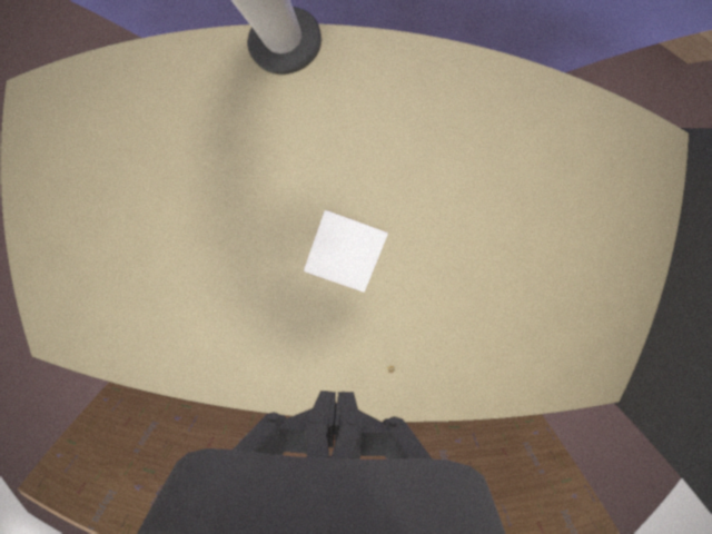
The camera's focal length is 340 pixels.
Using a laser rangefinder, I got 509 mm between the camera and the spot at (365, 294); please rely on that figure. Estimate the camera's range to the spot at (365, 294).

509 mm

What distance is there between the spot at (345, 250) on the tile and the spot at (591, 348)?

~534 mm

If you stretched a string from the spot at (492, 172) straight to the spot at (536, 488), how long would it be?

~801 mm

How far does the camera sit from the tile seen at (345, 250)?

~485 mm

